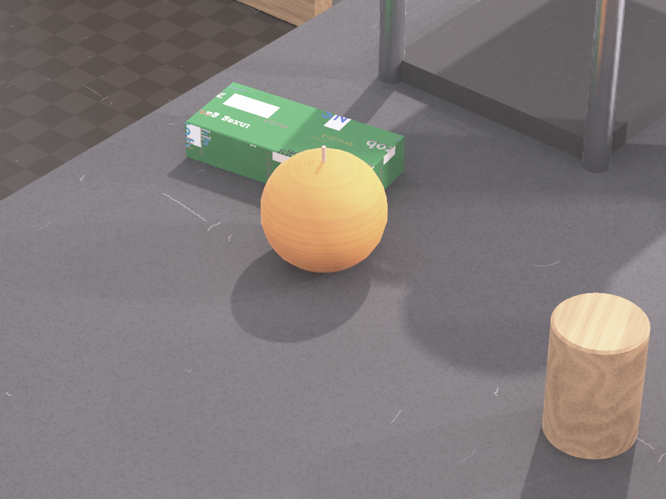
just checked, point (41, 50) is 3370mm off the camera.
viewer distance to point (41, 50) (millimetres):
3370
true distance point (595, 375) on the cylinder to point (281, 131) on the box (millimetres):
373
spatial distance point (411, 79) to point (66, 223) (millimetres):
310
